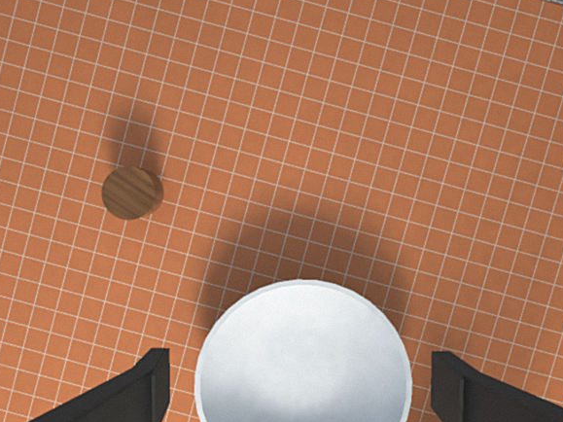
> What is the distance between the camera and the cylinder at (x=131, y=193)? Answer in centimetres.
About 25.4 centimetres.
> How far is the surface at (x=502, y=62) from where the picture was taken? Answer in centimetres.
About 28.9 centimetres.
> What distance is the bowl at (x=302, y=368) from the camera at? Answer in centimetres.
About 28.7 centimetres.
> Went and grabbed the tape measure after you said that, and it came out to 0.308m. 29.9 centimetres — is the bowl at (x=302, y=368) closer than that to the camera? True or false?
False.
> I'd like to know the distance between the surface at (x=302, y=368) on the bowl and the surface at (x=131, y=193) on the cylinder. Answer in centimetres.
About 15.4 centimetres.
